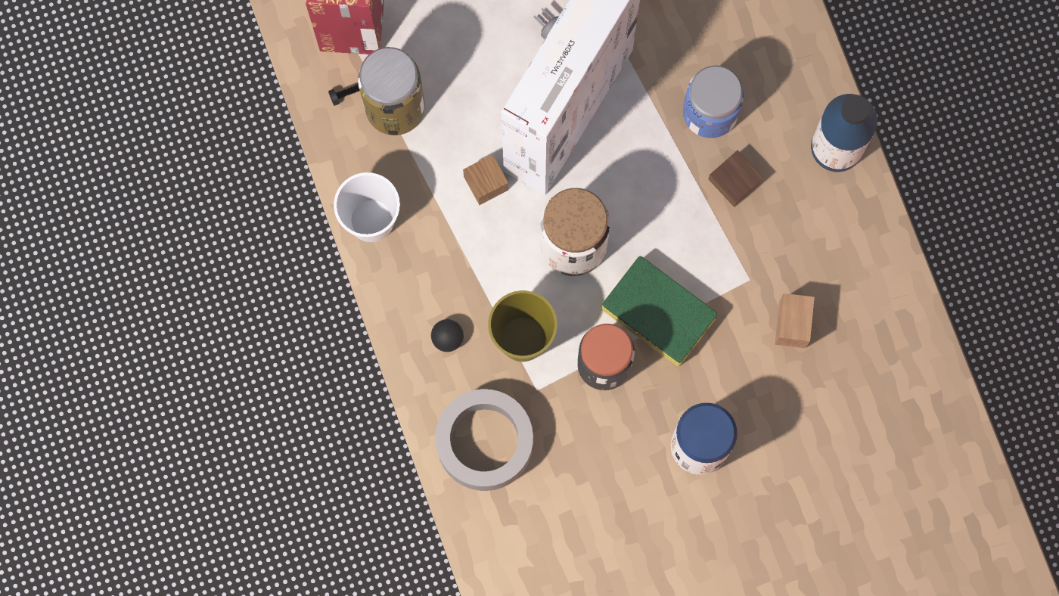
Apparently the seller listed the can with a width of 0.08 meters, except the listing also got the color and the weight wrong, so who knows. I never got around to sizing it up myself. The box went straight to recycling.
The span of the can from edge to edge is 0.06 meters.
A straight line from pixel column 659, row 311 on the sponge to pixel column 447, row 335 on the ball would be 0.24 meters long.
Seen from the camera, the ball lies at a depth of 2.82 meters.
